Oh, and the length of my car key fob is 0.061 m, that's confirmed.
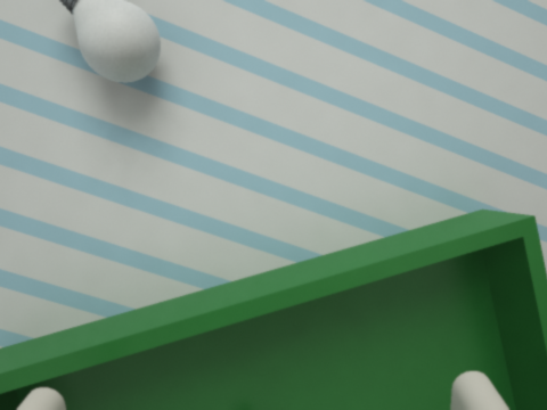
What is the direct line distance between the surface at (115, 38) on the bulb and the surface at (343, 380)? 0.154 m or so.
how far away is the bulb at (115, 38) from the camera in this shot It's 0.14 m away.
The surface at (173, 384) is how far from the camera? It's roughly 0.172 m from the lens.
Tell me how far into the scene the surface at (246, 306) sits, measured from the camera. Maybe 0.144 m.
